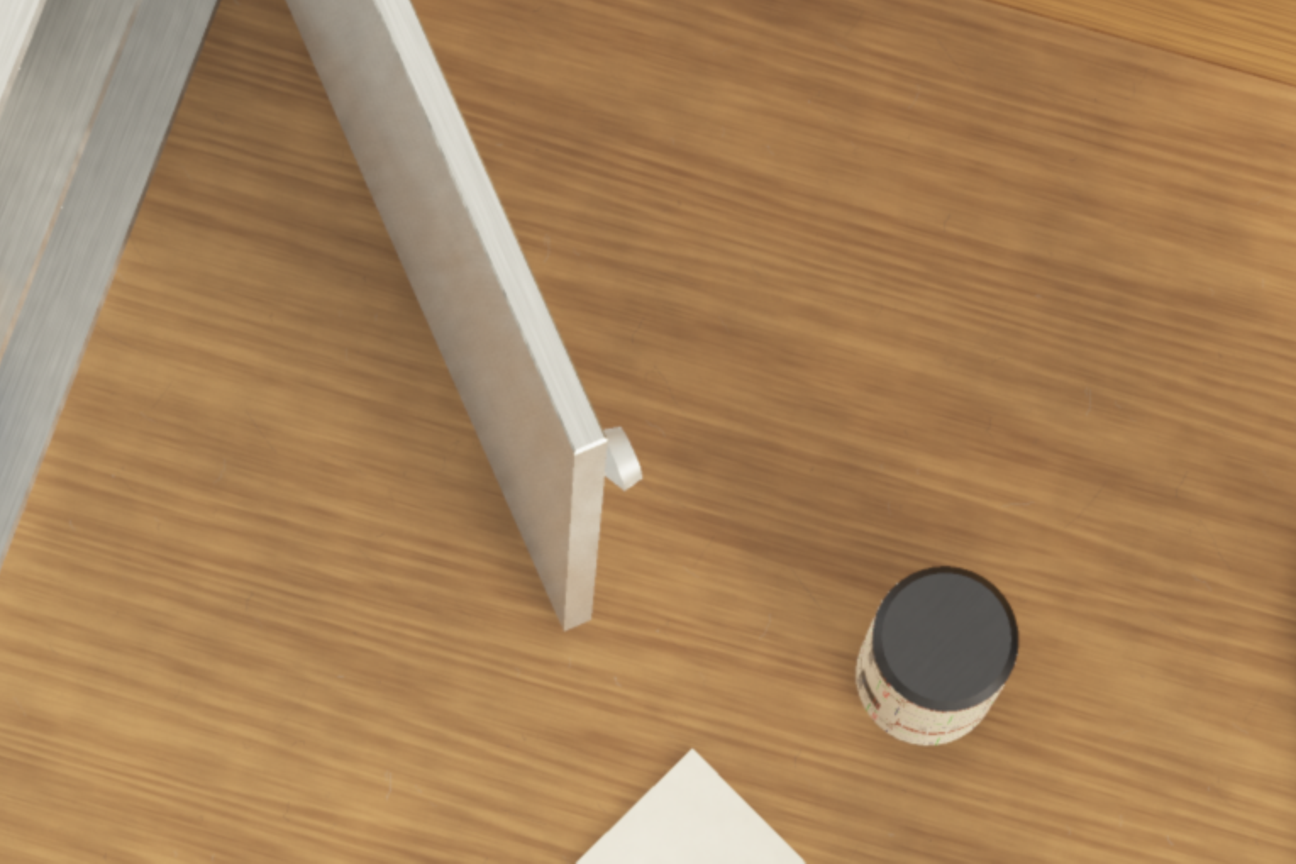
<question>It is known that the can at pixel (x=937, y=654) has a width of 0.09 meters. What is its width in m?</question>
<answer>0.09 meters</answer>
